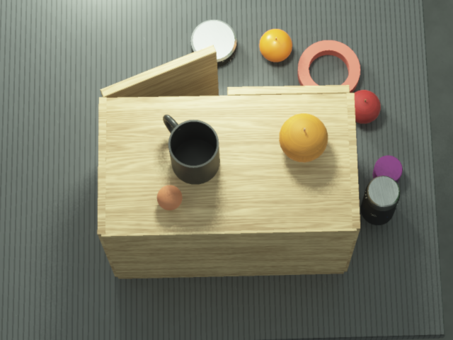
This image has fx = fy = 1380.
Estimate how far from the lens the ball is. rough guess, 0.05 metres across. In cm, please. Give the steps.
True size ≈ 3.8 cm
Opposite edges: (157, 197), (182, 197)
Apparent size = 182 - 157 = 25 px
Distance from the camera = focal length × true size / apparent size = 1380 × 3.8 / 25 = 209.8 cm
